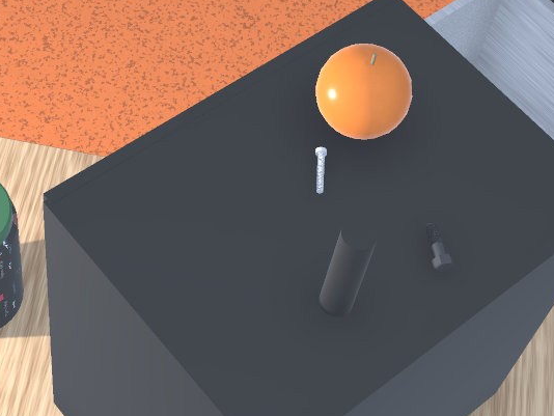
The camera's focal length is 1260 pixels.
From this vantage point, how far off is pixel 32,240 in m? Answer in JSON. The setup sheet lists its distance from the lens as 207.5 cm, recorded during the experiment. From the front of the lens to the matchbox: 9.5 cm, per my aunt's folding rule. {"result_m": 2.075}
